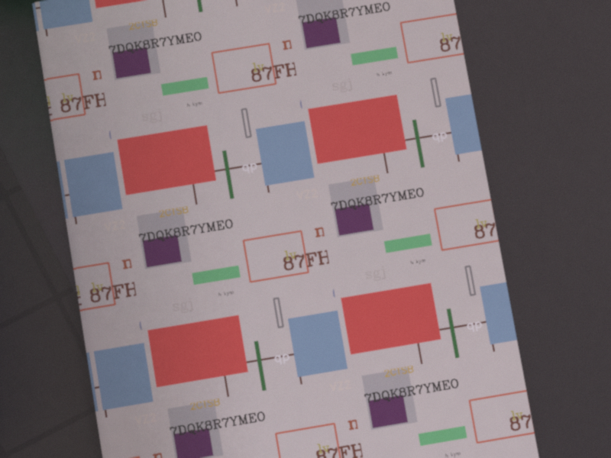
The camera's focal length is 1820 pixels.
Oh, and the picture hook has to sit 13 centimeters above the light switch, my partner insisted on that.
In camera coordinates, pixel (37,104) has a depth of 65 centimeters.
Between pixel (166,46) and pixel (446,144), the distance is 10 centimeters.
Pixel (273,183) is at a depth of 64 centimeters.
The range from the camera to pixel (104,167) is 63 centimeters.
